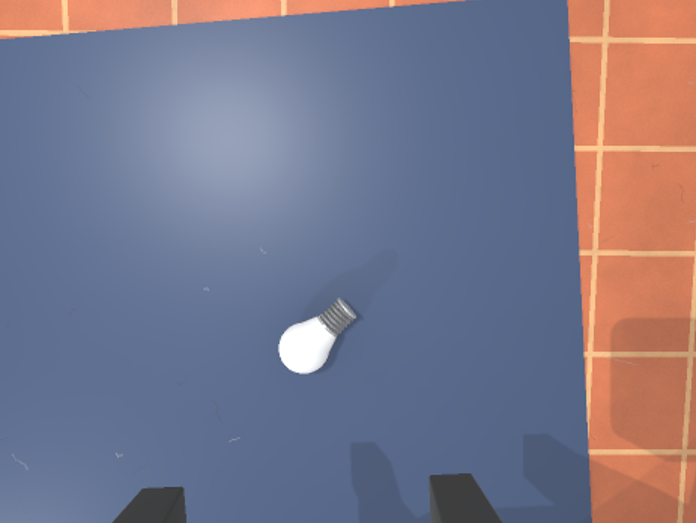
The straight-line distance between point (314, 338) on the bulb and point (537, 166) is 5.6 in.
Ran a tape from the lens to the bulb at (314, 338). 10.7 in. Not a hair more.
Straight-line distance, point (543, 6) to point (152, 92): 7.8 in.
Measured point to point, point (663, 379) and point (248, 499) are 9 in apart.
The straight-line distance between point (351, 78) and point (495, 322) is 5.7 in.
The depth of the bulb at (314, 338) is 10.7 in.
